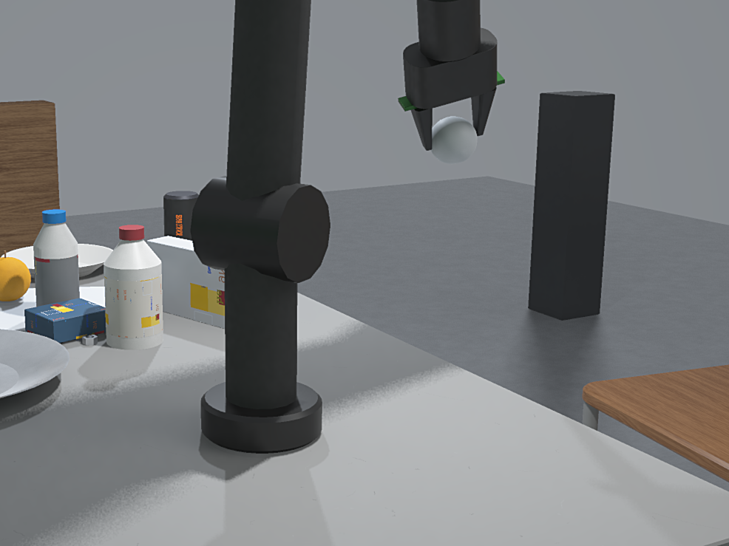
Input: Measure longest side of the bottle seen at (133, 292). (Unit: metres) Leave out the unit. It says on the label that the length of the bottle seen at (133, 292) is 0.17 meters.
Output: 0.17
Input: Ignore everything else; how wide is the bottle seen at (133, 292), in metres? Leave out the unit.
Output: 0.08
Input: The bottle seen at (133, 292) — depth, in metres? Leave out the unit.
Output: 1.44
